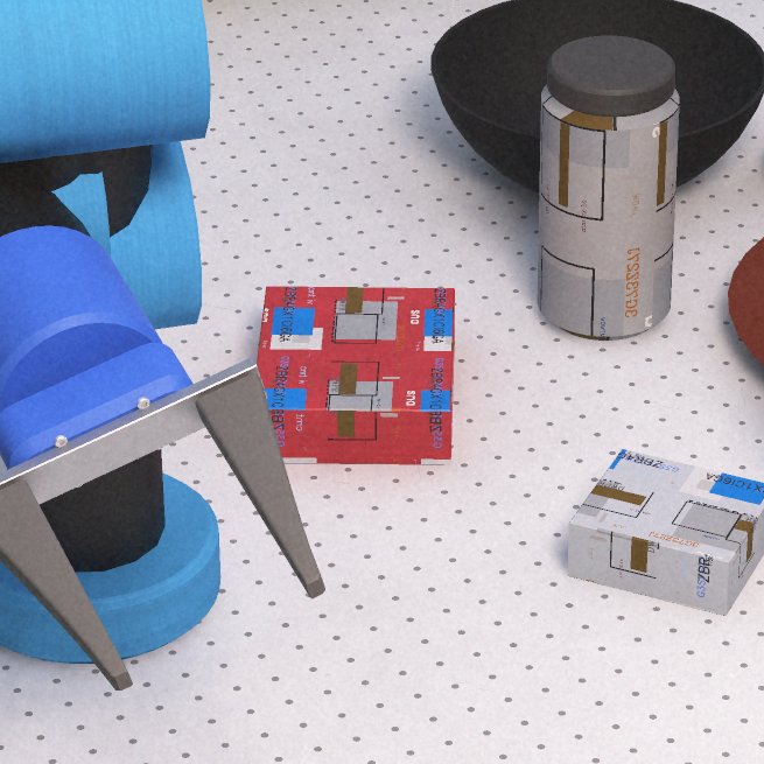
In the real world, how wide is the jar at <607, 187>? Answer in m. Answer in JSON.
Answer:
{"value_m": 0.07}
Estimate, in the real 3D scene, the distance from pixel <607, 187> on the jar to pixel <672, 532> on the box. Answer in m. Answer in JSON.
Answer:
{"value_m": 0.22}
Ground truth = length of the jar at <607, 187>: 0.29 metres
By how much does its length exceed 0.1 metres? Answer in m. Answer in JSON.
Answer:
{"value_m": 0.19}
